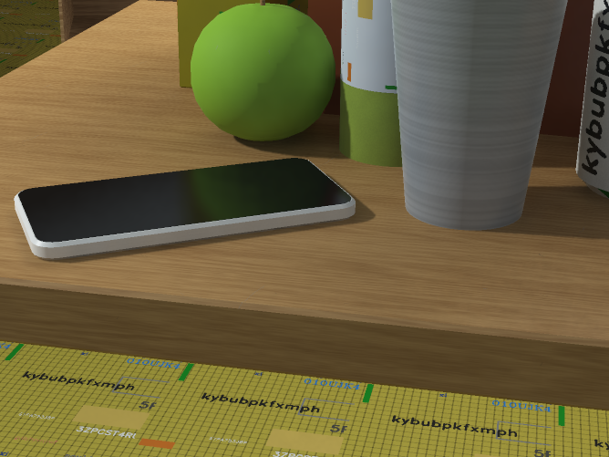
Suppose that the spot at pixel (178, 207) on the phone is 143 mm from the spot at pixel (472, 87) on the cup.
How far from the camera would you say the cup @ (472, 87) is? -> About 475 mm
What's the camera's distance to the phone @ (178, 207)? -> About 509 mm
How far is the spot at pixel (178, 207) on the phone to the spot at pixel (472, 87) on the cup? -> 143 mm
